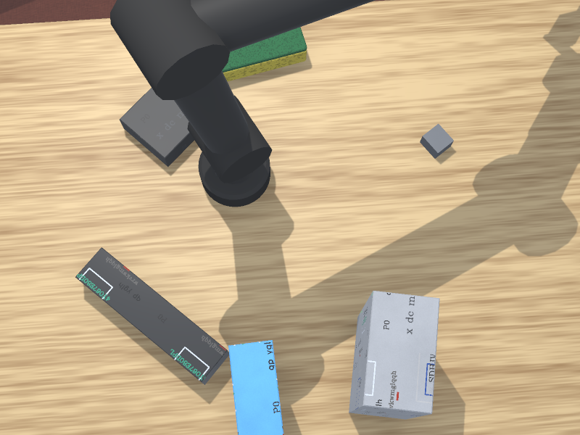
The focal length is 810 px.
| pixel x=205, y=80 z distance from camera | 58 centimeters |
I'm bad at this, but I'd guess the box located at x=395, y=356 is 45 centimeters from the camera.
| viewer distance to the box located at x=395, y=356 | 69.8 centimeters |
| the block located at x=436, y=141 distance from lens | 89.8 centimeters |
